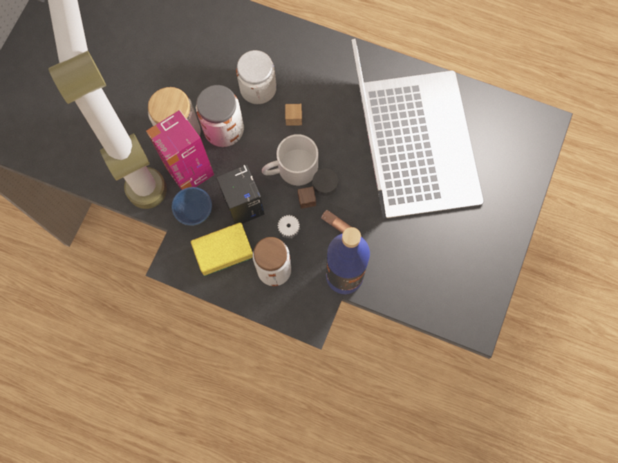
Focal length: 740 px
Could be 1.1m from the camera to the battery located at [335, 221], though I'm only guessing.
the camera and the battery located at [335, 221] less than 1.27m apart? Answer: no
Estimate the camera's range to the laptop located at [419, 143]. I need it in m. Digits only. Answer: 1.58
